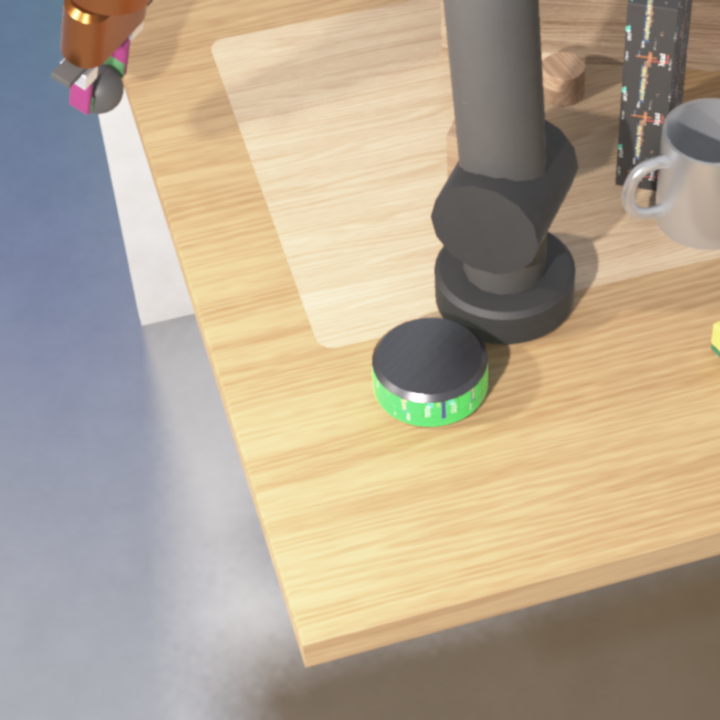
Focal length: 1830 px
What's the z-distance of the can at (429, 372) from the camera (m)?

approx. 1.32 meters

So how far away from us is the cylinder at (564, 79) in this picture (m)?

approx. 1.55 meters

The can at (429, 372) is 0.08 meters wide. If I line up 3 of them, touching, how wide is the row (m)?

0.24 meters

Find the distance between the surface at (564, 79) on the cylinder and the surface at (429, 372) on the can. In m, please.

approx. 0.34 meters

